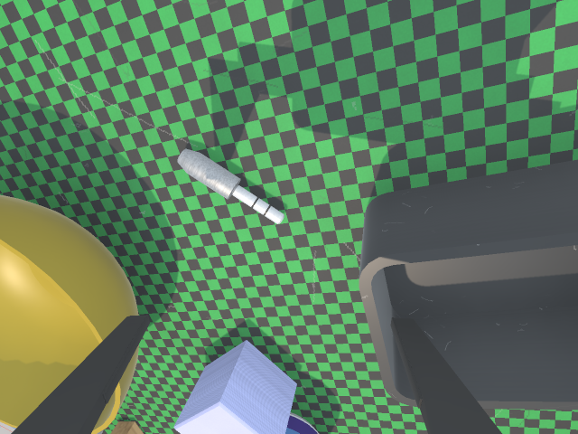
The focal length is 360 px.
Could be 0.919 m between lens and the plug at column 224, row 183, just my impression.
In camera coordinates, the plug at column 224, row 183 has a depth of 0.18 m.
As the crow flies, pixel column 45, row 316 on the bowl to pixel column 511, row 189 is 0.313 m.
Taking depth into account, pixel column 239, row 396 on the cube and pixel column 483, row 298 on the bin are 0.15 m apart.
